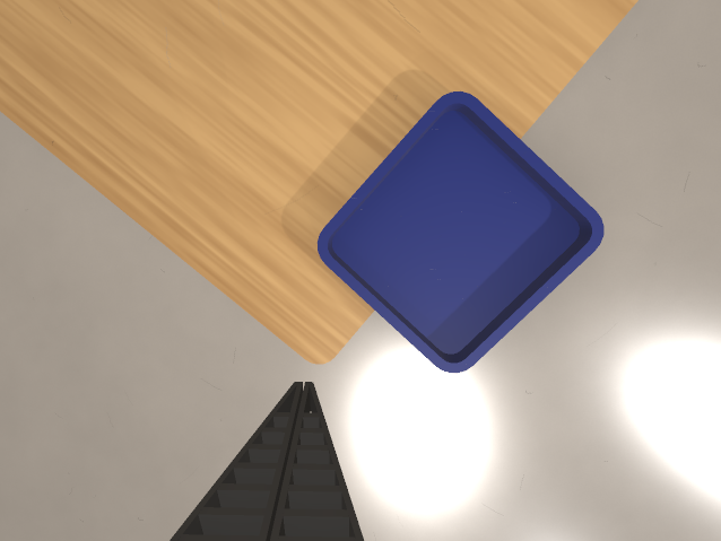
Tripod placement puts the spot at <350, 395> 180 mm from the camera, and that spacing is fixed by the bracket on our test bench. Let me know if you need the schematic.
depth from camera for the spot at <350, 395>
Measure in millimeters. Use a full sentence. The range from the camera to the spot at <350, 395> is 180 mm.
